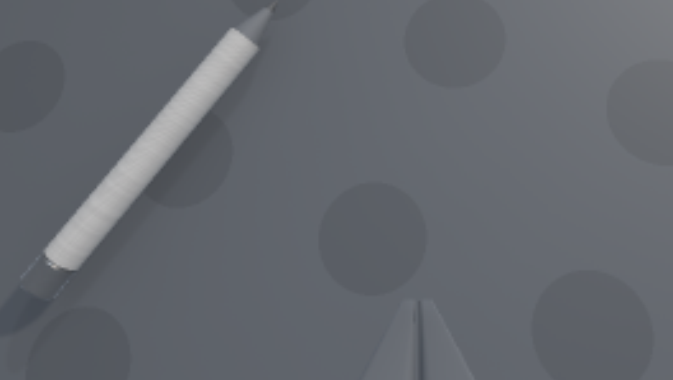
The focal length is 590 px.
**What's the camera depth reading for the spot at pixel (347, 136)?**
~15.5 centimetres

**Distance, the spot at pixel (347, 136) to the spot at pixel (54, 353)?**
~9 centimetres

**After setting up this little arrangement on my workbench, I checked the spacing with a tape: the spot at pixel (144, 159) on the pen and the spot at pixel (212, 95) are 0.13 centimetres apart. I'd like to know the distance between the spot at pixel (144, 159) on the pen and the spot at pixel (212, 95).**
Roughly 2.3 centimetres. The 0.13 centimetres figure must have the wrong number or unit.

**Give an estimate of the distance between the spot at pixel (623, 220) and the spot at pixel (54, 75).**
~16 centimetres

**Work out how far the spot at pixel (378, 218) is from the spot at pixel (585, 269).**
~5.1 centimetres

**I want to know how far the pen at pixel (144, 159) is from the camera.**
~15.9 centimetres

